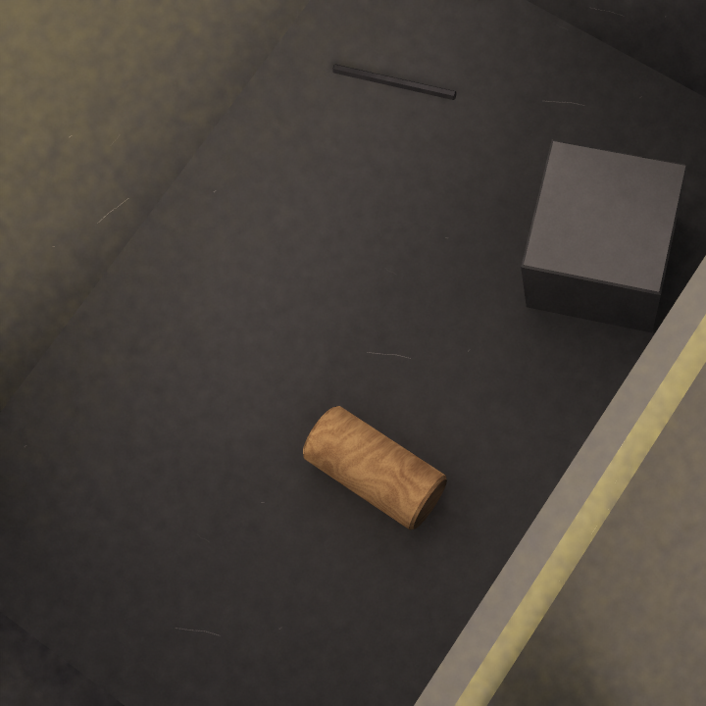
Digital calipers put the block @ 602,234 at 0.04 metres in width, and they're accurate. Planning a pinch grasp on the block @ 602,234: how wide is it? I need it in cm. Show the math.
True size ≈ 4.0 cm, as given
So the width is 4.0 cm.
